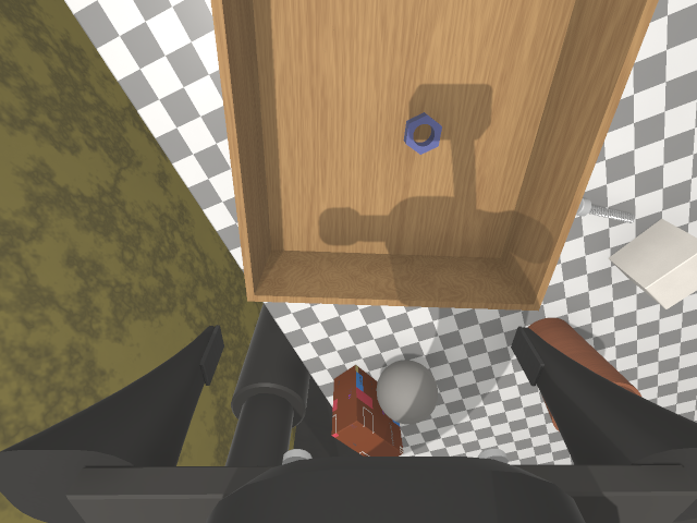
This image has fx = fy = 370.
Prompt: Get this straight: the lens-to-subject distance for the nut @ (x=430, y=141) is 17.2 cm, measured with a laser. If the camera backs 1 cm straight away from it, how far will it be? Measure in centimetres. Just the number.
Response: 18.2

